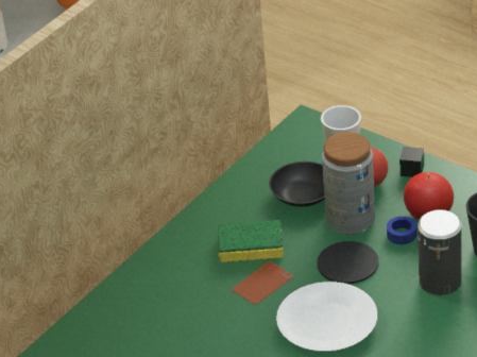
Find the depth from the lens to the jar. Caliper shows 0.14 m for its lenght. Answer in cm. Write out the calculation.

Real span ≈ 14.0 cm (given)
Edges: (346, 132), (351, 234)
Span in pixels = √((351 - 346)² + (234 - 132)²) = 102 px
Focal length ≈ 1930 px
Depth = focal length · real span / span in pixels = 1930 · 14.0 / 102 = 264.9 cm
